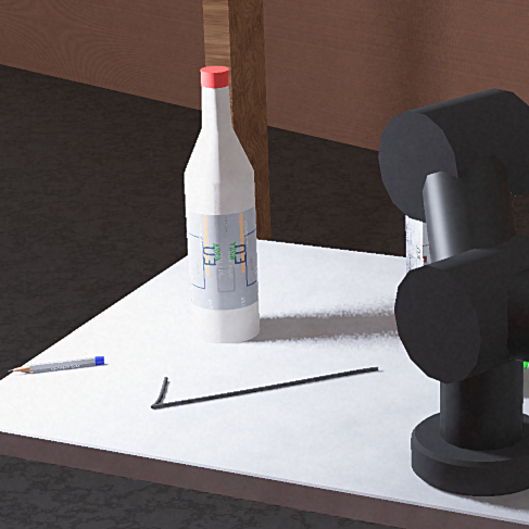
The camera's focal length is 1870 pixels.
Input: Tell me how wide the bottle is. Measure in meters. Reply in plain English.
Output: Width-wise, the bottle comes in at 0.07 metres.
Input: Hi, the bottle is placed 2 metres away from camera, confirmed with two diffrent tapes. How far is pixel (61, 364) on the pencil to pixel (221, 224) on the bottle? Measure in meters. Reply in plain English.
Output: Going straight from pixel (61, 364) on the pencil to pixel (221, 224) on the bottle covers 0.23 metres.
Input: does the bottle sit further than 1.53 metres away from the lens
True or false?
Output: true
